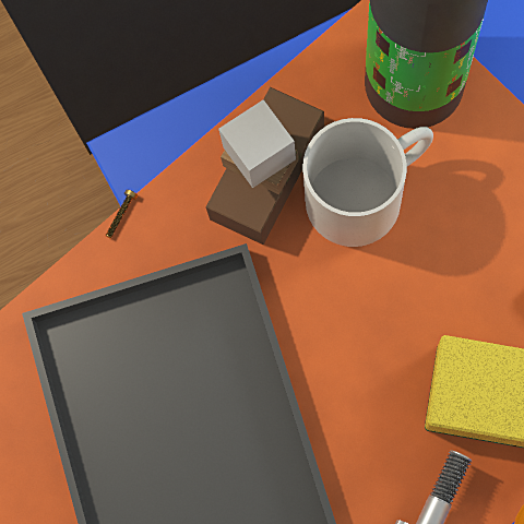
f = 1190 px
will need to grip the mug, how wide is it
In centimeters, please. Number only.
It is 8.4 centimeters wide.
8.4
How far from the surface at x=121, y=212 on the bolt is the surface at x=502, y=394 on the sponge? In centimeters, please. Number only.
35.3
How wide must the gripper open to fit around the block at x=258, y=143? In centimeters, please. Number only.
4.8
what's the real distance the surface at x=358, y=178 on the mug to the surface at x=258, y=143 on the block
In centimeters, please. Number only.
12.8
